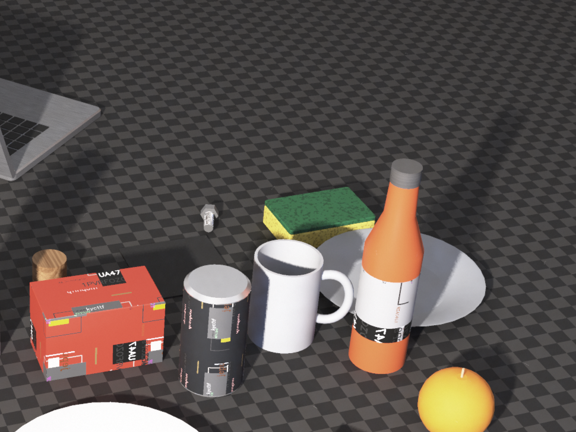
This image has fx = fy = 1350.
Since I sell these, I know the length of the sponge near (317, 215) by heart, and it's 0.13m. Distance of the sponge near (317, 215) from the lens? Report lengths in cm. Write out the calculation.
True span ≈ 13.0 cm (as stated)
Endpoints: (267, 227), (371, 210)
Span in pixels = √((371 − 267)² + (227 − 210)²) = 105 px
Distance = focal length × true span / span in pixels = 1350 × 13.0 / 105 = 167.1 cm
